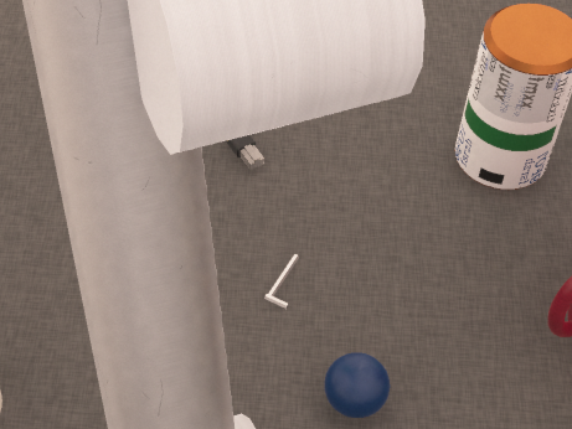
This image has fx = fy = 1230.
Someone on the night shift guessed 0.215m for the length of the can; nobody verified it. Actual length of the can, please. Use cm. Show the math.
Depth ≈ 83.2 cm
Edges: (486, 185), (545, 7)
Size in pixels = √((545 − 486)² + (185 − 7)²) = 188 px
True size = depth × size in pixels ÷ focal length = 83.2 × 188 ÷ 1230 = 12.7 cm
